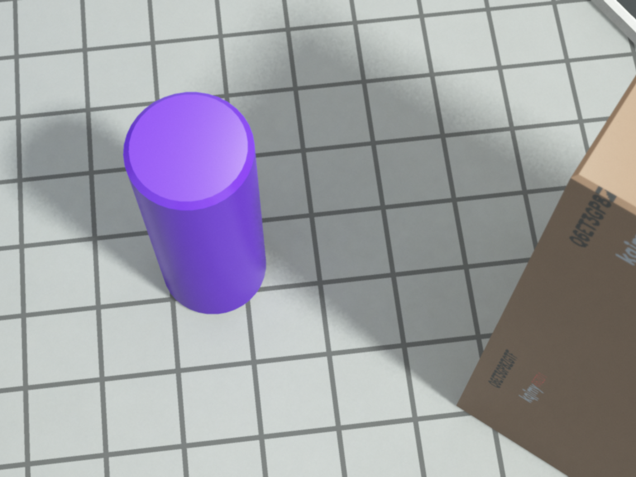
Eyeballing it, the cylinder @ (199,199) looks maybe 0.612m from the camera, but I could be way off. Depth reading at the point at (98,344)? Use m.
0.323m
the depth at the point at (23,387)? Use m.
0.318m
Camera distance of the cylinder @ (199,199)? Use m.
0.255m
